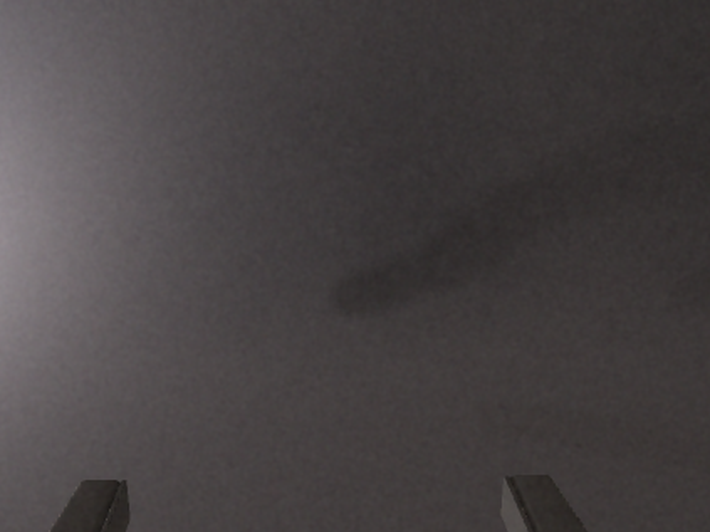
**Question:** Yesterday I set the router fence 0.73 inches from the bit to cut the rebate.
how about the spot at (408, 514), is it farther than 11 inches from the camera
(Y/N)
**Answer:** N

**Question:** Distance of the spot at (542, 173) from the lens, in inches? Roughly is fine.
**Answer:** 8

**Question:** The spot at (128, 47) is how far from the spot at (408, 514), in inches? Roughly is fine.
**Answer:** 6

